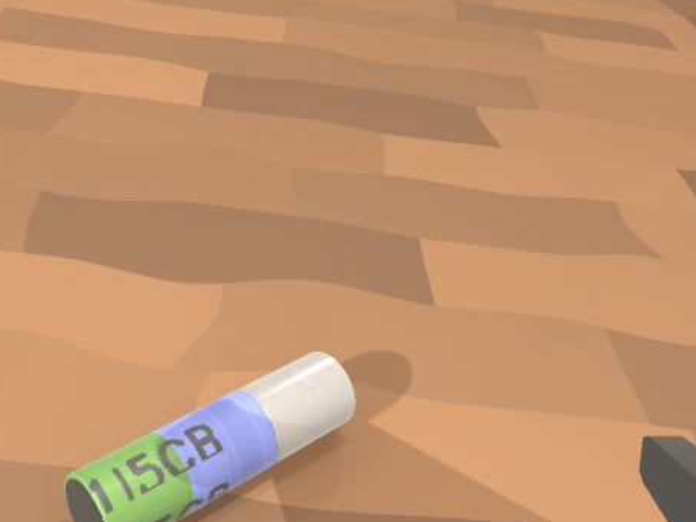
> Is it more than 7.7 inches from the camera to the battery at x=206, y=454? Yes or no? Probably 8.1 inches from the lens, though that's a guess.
no
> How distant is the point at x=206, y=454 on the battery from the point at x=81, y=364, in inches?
2.1
